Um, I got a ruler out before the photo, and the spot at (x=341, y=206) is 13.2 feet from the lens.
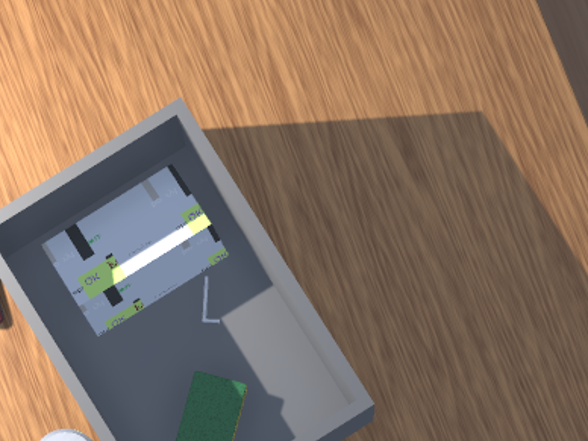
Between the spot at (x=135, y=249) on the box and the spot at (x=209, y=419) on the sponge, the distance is 0.7 feet.
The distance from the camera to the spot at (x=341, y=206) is 13.2 feet.
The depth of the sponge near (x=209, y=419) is 13 feet.
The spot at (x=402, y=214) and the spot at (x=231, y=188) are 0.9 feet apart.
